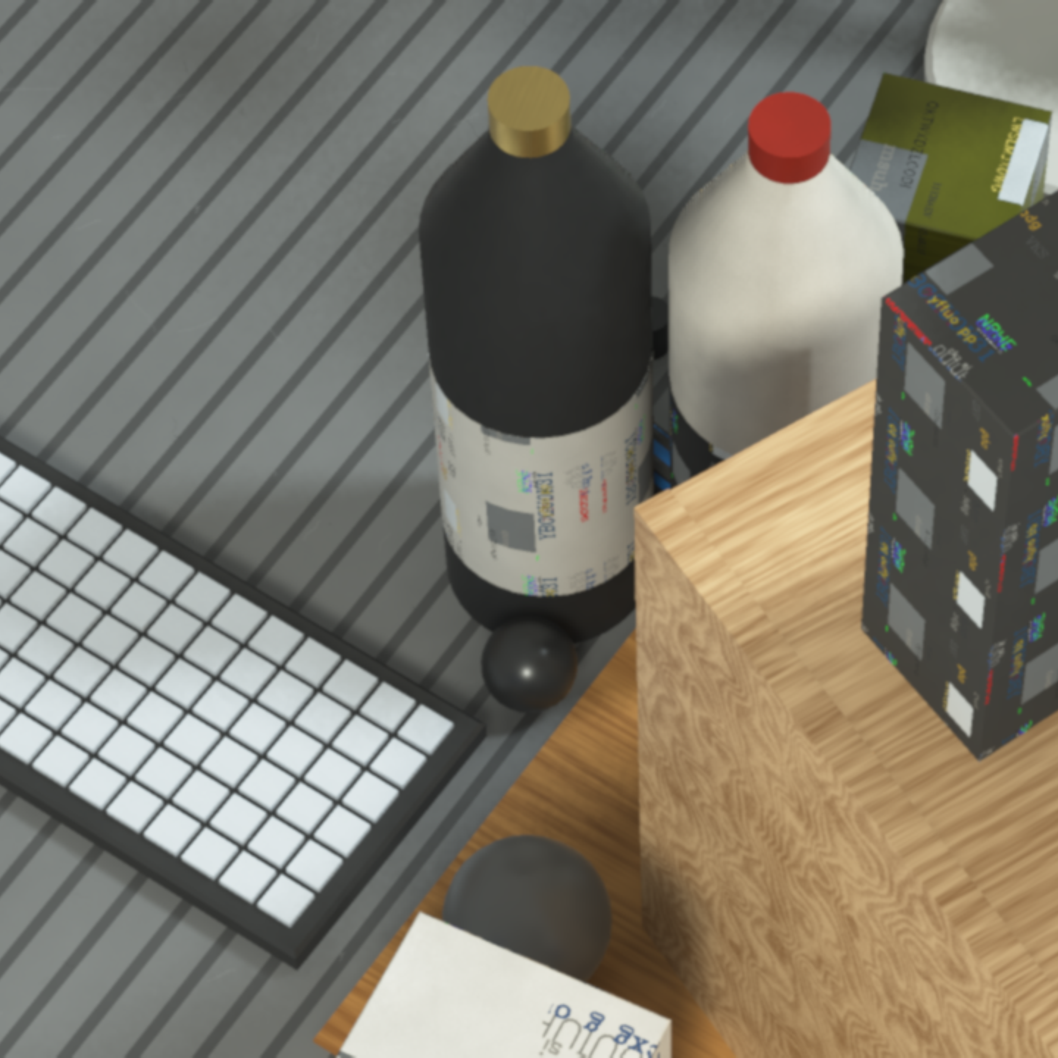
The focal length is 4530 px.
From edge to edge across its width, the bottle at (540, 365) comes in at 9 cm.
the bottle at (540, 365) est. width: 9 cm
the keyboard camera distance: 196 cm
